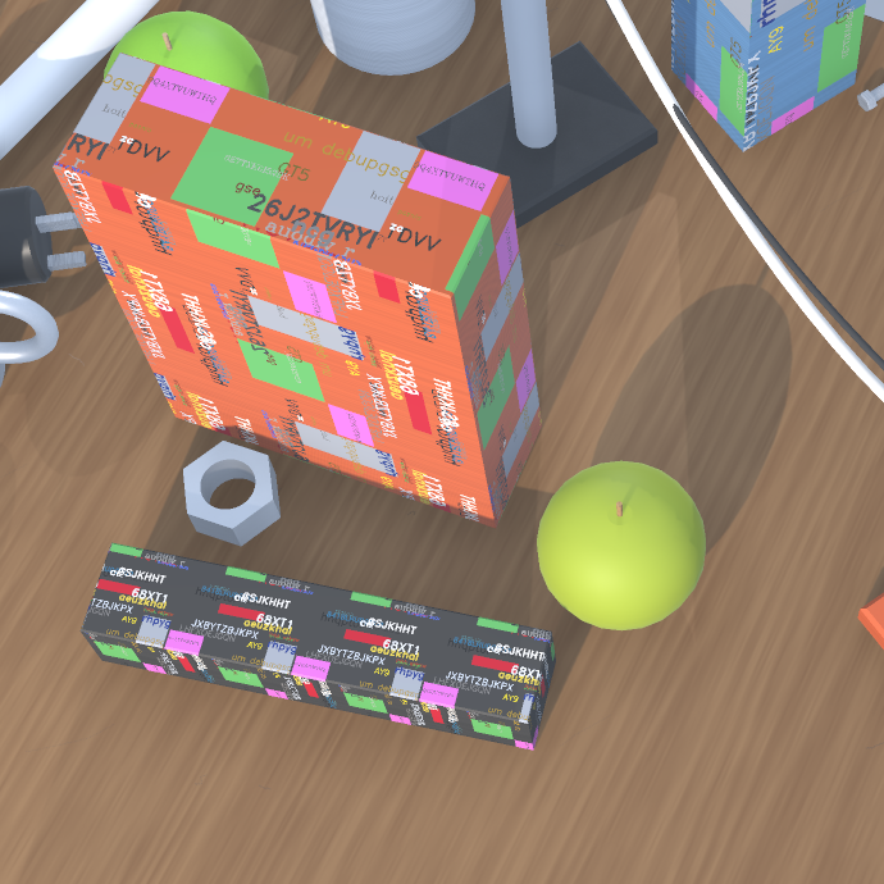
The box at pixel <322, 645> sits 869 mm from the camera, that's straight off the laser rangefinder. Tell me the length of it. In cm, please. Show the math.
Depth = 86.9 cm (as stated)
Endpoints: (92, 597), (548, 692)
Apparent size = √((548 − 92)² + (692 − 597)²) = 466 px
Focal length ≈ 2040 px
Physical size = depth × apparent size / focal length = 86.9 × 466 / 2040 = 19.9 cm
